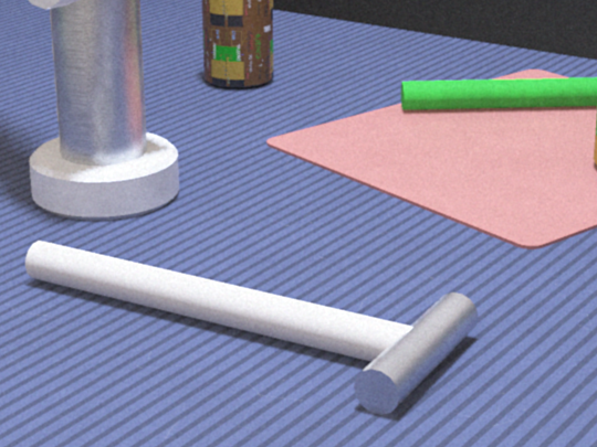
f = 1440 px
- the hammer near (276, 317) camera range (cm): 84.2
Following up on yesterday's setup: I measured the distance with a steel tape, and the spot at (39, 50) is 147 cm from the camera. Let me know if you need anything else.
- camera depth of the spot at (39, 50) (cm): 147
